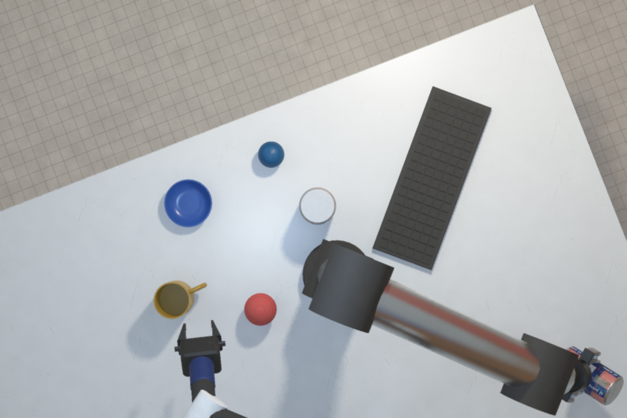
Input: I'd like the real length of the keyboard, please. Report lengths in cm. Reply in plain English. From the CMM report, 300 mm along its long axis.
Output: The longest visible dimension of the keyboard is 30 centimetres.
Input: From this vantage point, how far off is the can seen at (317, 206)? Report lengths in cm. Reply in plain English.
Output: Along the camera's viewing axis, the can seen at (317, 206) is 210 centimetres out.
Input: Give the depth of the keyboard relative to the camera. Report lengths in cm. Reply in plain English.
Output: Along the camera's viewing axis, the keyboard is 218 centimetres out.
